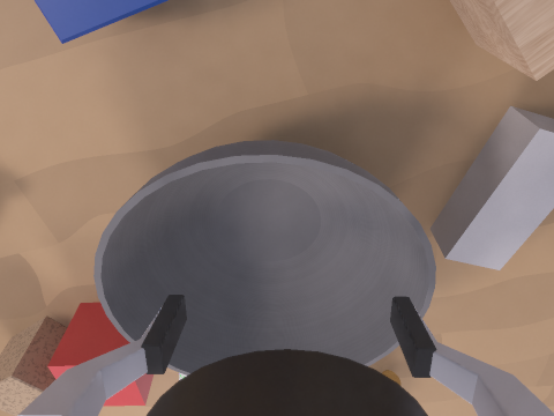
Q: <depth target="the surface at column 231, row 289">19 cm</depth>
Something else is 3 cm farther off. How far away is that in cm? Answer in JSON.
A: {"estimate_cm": 22}
